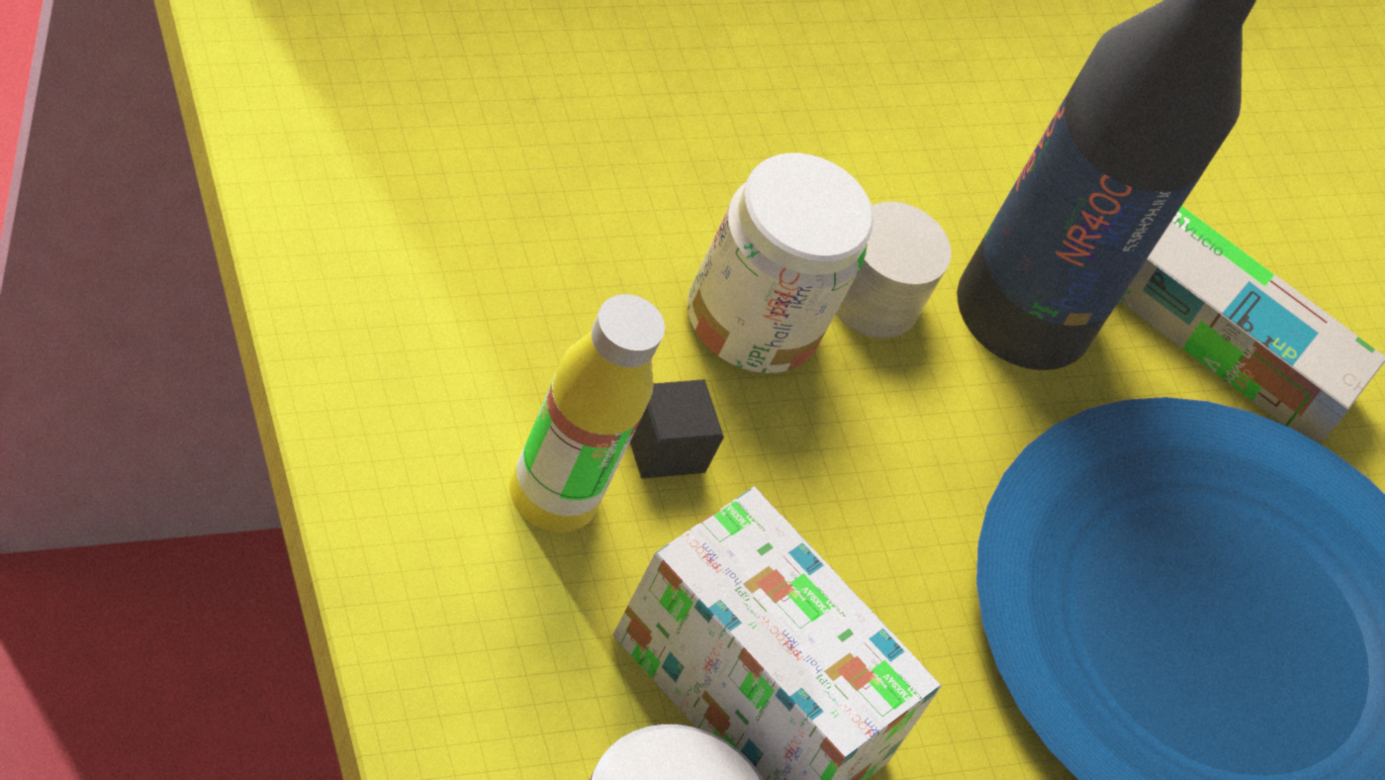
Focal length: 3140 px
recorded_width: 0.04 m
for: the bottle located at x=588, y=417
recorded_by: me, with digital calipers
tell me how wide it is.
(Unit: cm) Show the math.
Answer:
Actual size ≈ 4.0 cm (from the question)
So the width is 4.0 cm.
